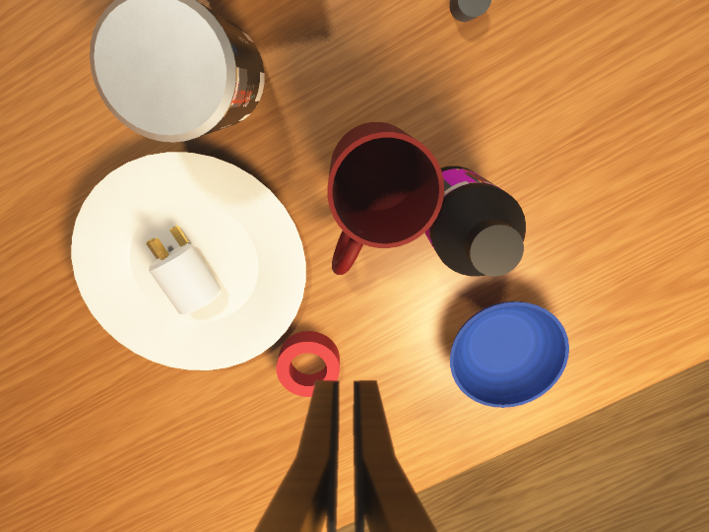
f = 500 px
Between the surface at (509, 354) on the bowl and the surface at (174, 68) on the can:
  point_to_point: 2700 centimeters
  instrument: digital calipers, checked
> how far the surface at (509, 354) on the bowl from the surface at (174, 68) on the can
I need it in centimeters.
It looks closer to 33.9 centimeters, so I'd double-check that 2700 centimeters.
